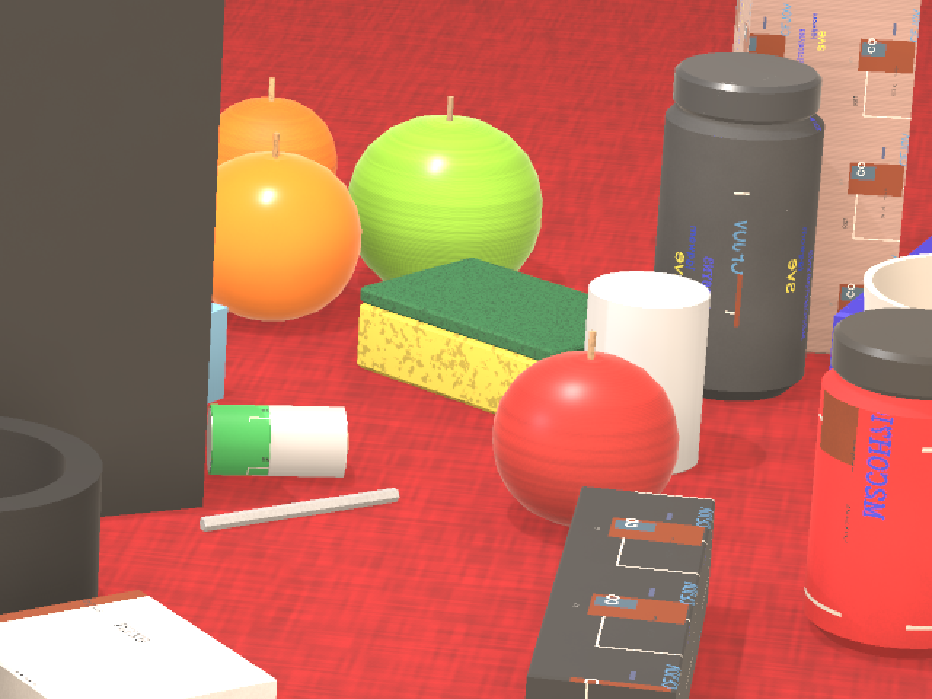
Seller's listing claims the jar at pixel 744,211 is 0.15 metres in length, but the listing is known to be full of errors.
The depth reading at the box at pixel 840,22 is 1.81 metres.
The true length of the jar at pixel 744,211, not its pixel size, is 0.13 metres.
